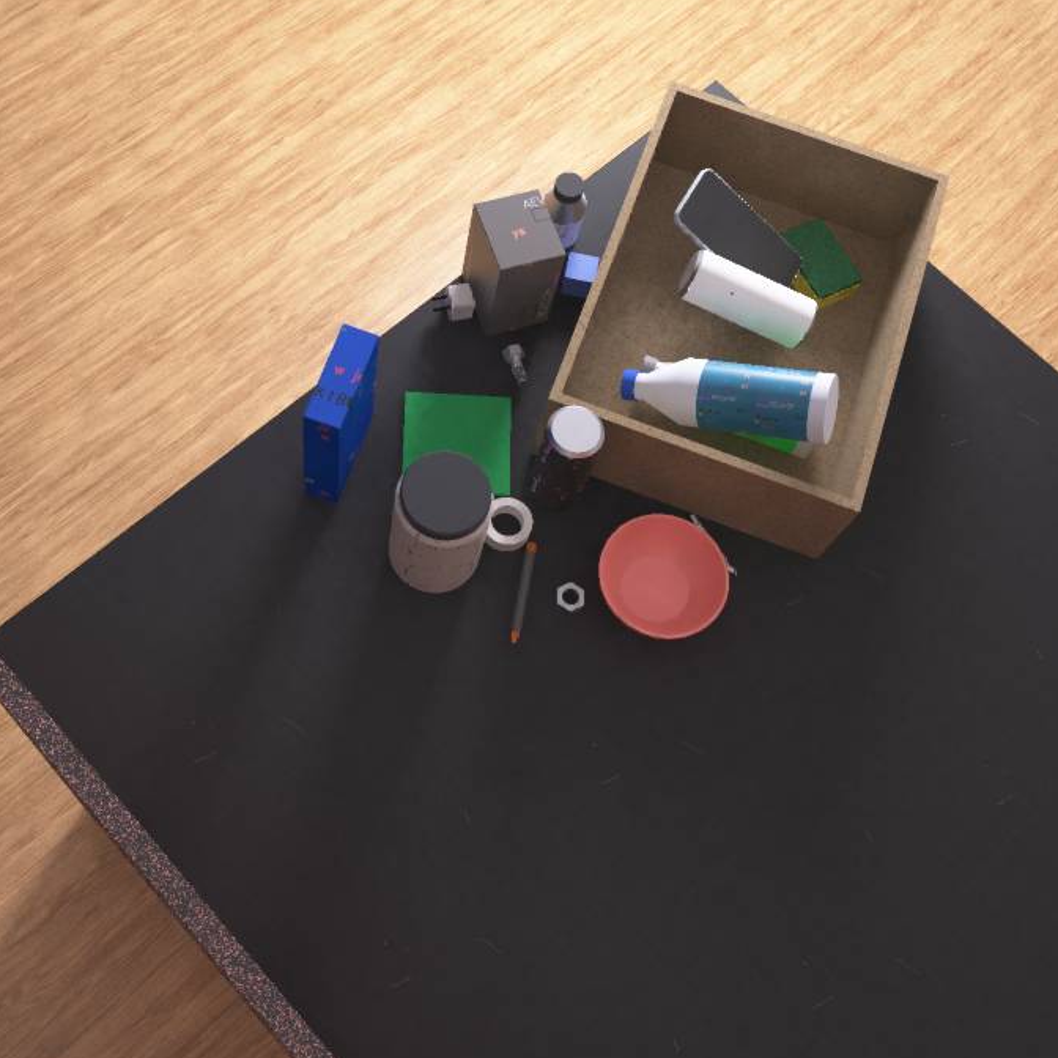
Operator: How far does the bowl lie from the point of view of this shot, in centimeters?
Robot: 136cm
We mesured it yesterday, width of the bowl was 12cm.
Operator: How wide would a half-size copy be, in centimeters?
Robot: 6cm
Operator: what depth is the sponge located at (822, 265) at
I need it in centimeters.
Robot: 147cm
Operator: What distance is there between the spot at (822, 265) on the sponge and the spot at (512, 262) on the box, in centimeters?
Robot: 36cm
